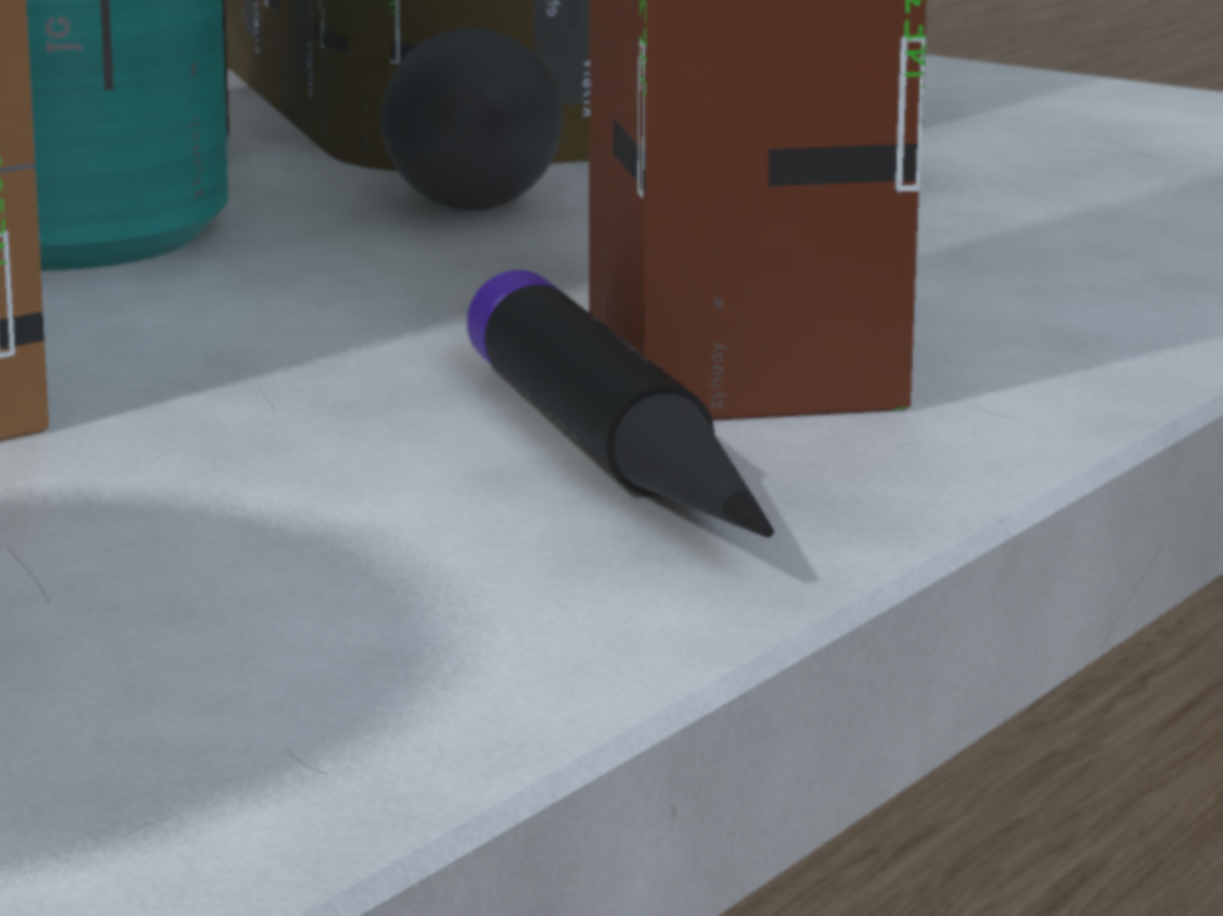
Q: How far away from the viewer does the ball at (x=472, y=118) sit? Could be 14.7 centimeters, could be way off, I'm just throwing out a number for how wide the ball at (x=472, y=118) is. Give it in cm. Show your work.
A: True size ≈ 3.2 cm
Opposite edges: (382, 119), (561, 119)
Size in the image = 561 - 382 = 179 px
Focal length ≈ 2900 px
Distance = focal length * true size / size in the image = 2900 * 3.2 / 179 = 51.8 cm
